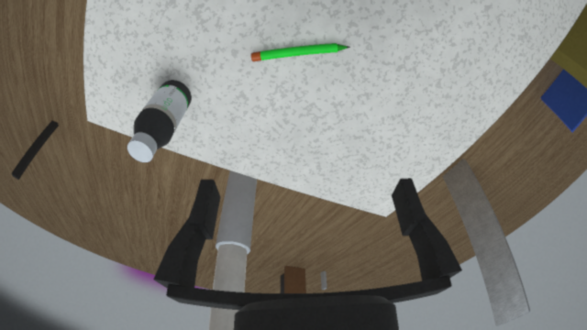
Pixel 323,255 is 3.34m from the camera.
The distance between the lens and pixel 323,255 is 3.34m.
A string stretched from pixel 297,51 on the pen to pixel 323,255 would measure 3.39m.
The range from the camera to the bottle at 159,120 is 0.29m.
